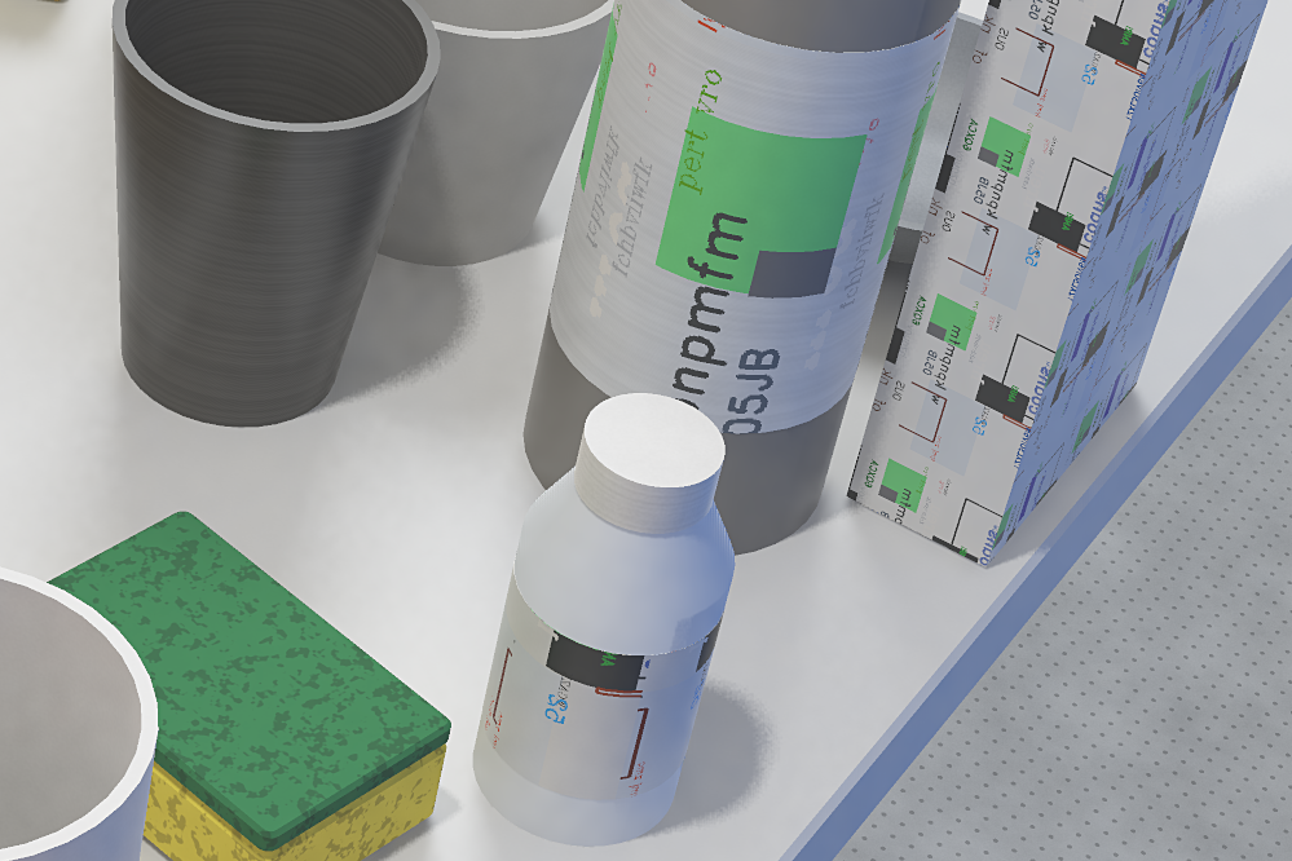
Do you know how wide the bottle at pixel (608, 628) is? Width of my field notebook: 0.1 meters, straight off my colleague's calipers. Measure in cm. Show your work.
Depth ≈ 84.7 cm
Opposite edges: (507, 593), (714, 645)
Size in pixels = √((714 − 507)² + (645 − 593)²) = 213 px
Focal length ≈ 3950 px
True size = depth × size in pixels ÷ focal length = 84.7 × 213 ÷ 3950 = 4.6 cm
